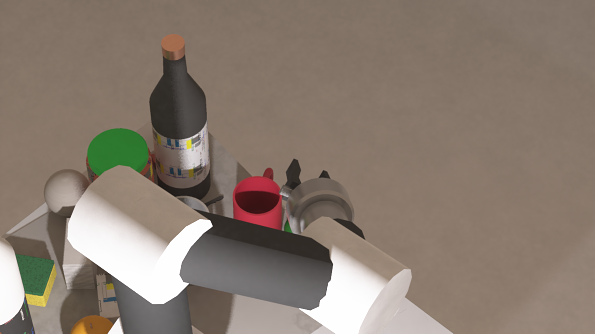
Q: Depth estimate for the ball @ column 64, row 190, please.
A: 1.96 m or so.
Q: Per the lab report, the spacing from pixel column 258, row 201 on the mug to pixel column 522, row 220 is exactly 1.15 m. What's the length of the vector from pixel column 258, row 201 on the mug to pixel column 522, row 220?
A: 1.15 m
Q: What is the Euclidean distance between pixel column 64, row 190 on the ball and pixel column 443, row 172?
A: 1.3 m
